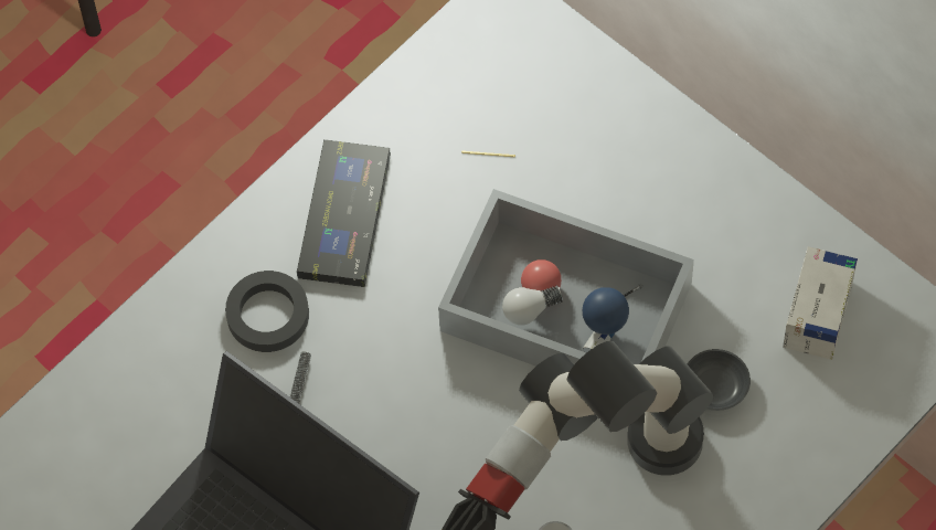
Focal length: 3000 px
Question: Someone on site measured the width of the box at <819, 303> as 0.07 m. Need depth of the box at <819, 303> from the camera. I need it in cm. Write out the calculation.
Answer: Physical size ≈ 7.0 cm, as given
Edge pixels: (794, 296), (845, 309)
Size in the image = √((845 - 794)² + (309 - 296)²) = 53 px
Depth = focal length × physical size / size in the image = 3000 × 7.0 / 53 = 396.2 cm
